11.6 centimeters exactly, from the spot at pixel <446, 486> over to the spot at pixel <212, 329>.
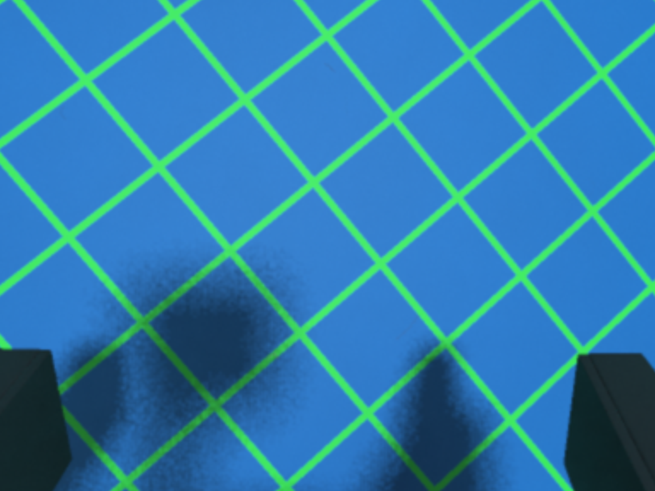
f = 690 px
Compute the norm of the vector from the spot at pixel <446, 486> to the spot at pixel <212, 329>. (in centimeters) 11.6 centimeters.
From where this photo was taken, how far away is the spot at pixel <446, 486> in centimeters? 28.8 centimeters.
